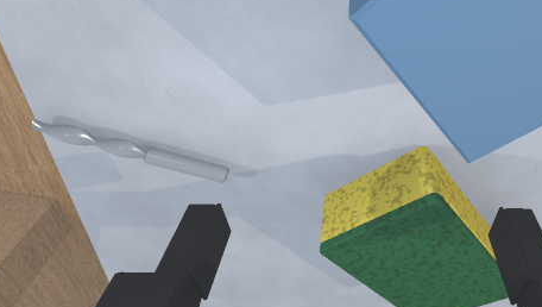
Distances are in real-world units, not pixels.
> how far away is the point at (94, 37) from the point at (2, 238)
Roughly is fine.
About 70 in.
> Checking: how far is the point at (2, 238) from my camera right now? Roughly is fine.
About 65 in.
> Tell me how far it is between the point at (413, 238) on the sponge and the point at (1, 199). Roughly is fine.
About 78 in.
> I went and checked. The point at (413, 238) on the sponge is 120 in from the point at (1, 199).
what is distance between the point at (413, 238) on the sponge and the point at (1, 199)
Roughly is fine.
120 in.
